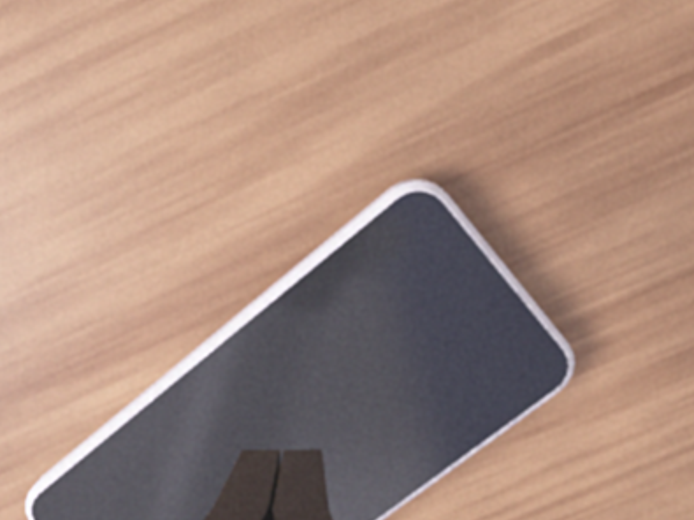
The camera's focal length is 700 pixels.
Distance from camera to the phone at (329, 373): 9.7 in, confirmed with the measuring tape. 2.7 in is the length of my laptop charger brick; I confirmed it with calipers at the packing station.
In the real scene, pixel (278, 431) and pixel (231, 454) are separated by 0.8 in, point to point.
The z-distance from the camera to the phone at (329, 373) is 9.7 in.
